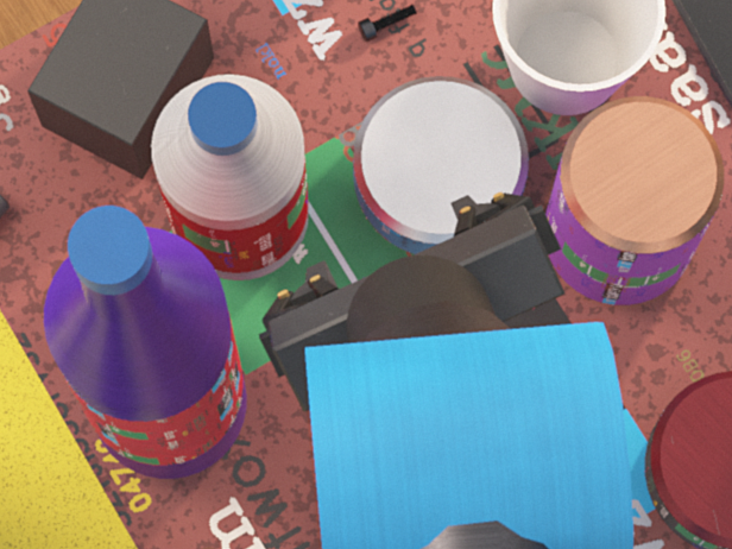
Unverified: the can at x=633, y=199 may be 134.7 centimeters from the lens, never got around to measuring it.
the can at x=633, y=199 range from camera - 111.3 centimeters
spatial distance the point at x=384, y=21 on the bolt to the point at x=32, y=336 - 23.6 centimeters
